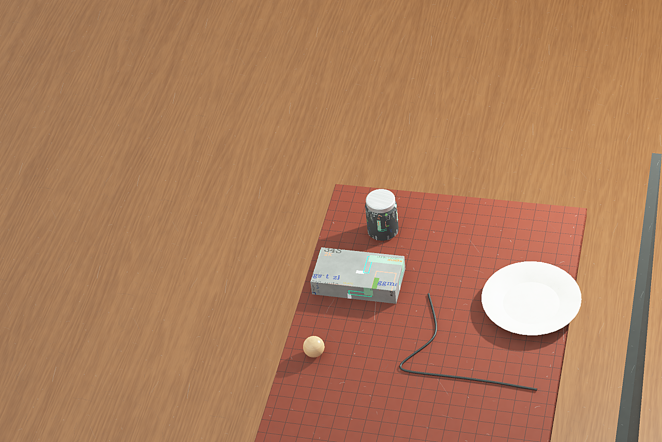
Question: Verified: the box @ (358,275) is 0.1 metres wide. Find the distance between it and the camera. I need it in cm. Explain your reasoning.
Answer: True size: about 10.0 cm (as stated)
Edge pixels: (355, 299), (360, 251)
Apparent size = sqrt((360 - 355)^2 + (299 - 251)^2) = 48 px
Focal length: about 1630 px
Depth = focal length * true size / apparent size = 1630 * 10.0 / 48 = 339.6 cm
